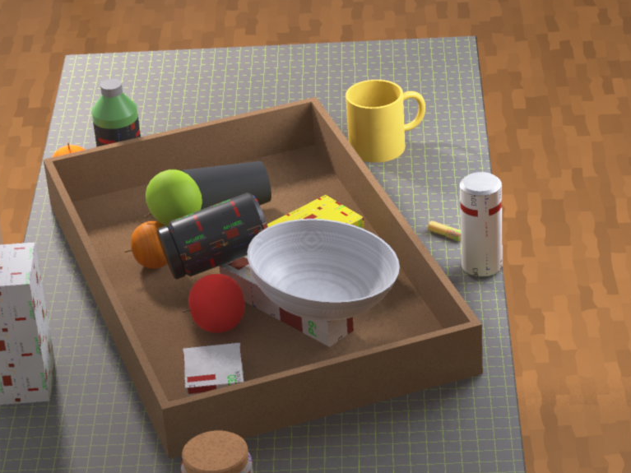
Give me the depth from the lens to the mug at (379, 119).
Around 2.88 m
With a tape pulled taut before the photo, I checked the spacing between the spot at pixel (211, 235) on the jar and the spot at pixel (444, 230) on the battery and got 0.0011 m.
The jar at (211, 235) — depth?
Around 2.59 m
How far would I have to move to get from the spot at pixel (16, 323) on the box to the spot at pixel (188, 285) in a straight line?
Around 0.32 m
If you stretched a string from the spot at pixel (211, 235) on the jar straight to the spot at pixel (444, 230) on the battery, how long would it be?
About 0.34 m, going by the photo. Is 0.0011 m a typo?
